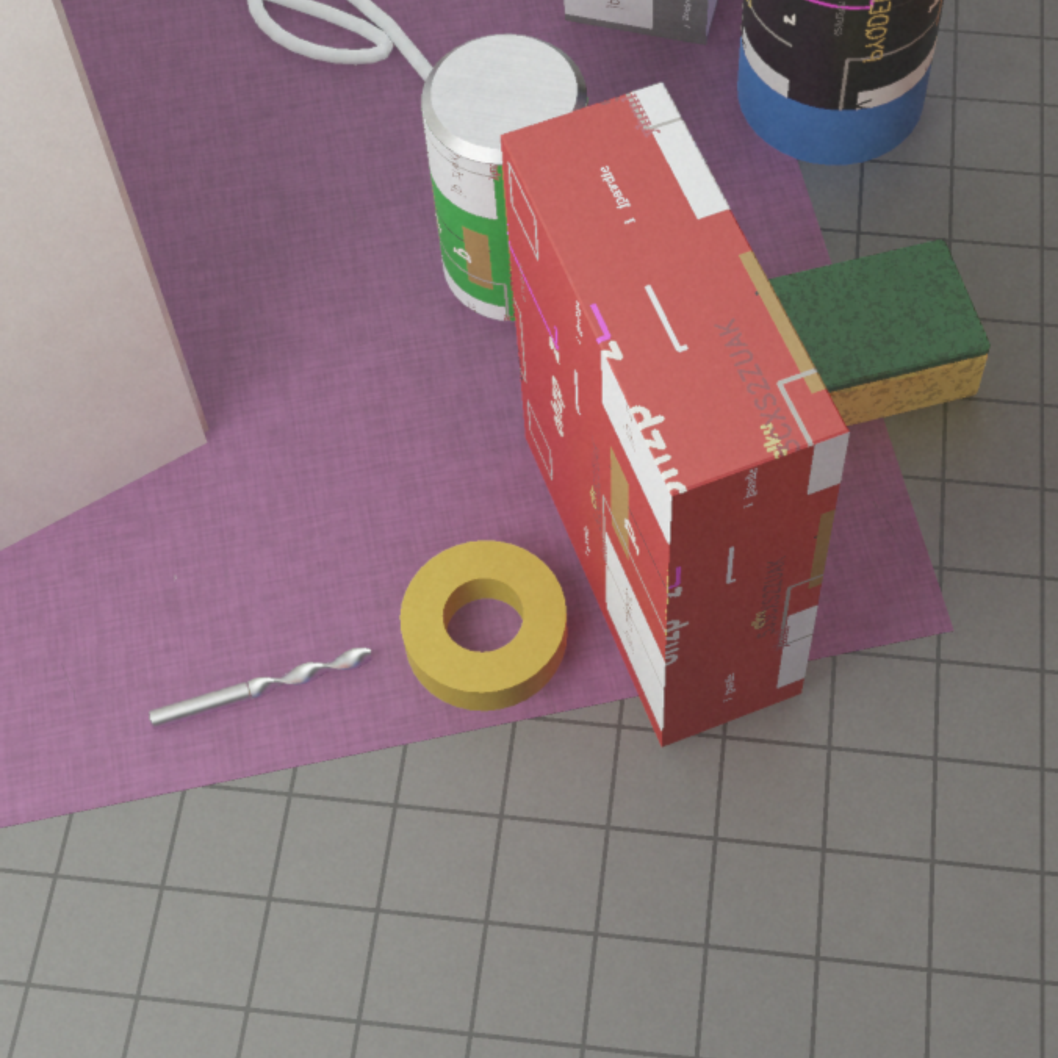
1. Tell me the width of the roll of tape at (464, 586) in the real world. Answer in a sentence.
I'd estimate 6.5 cm.
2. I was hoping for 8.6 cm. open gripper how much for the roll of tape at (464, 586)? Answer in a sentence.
It's about 6.5 cm across.
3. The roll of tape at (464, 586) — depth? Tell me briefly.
82.4 cm from the camera.
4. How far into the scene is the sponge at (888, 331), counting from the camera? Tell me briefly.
About 85.8 cm.
